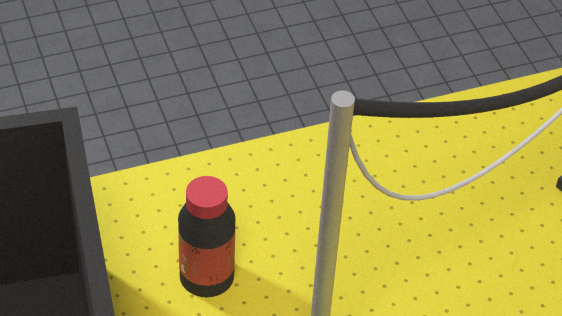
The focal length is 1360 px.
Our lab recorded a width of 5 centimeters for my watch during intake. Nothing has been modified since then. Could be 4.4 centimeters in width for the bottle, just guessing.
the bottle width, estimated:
4.1 centimeters
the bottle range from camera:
98.4 centimeters
